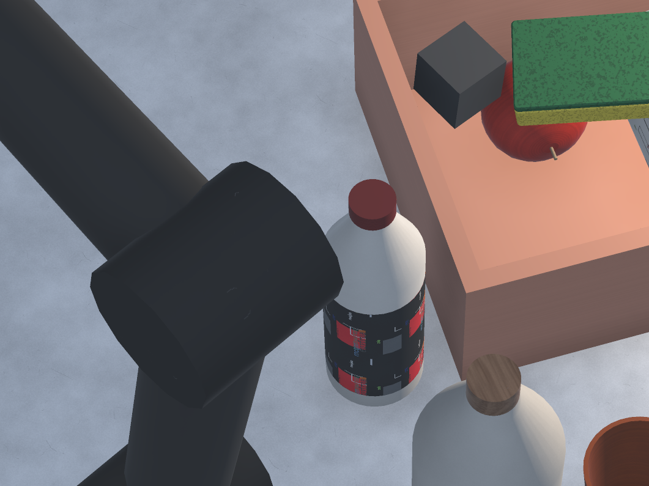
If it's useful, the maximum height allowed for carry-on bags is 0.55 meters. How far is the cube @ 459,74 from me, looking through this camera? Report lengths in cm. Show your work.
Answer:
Physical size ≈ 6.1 cm
Opposite edges: (429, 104), (489, 44)
Size in pixels = sqrt((489 - 429)^2 + (104 - 44)^2) = 85 px
Focal length ≈ 2400 px
Depth = focal length * physical size / size in pixels = 2400 * 6.1 / 85 = 172.2 cm
